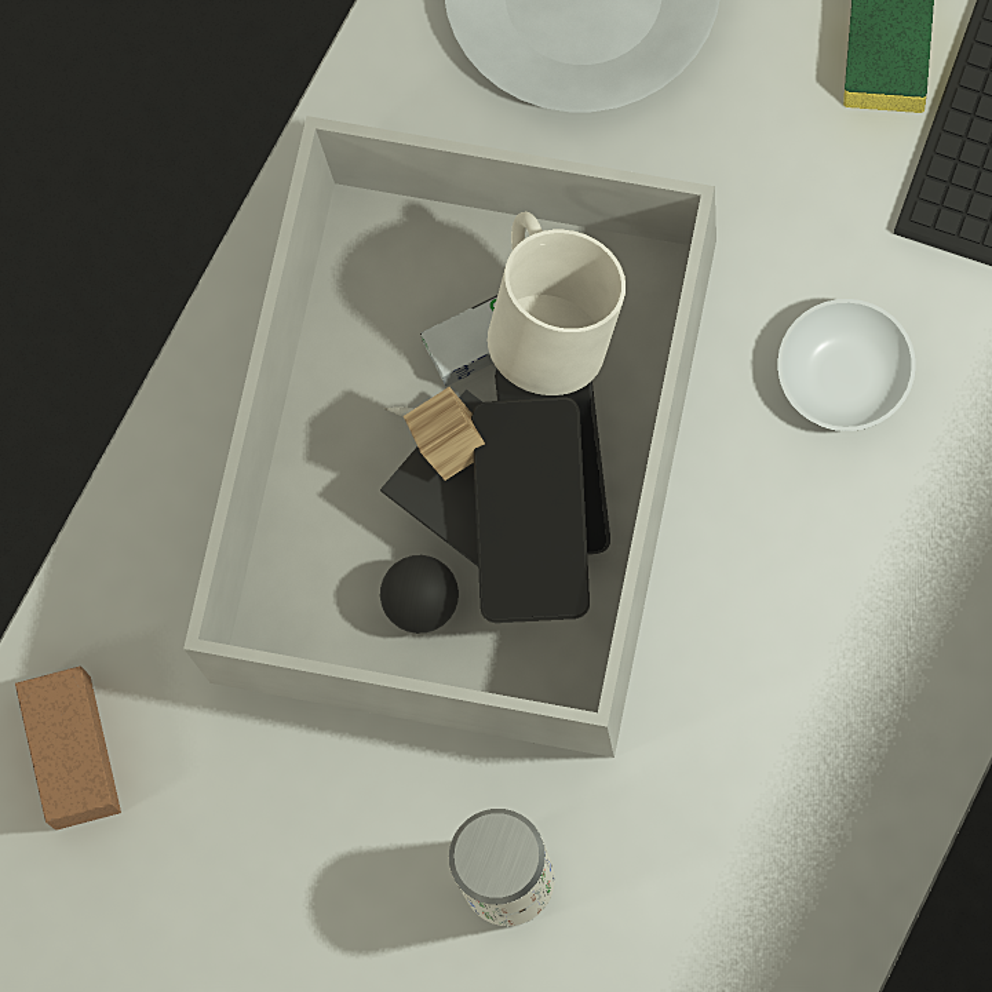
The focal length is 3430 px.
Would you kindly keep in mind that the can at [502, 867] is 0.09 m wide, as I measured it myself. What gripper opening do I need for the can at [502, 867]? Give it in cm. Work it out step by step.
Actual size = 9.0 cm, as given
There's nothing to calculate: the width is 9.0 cm.
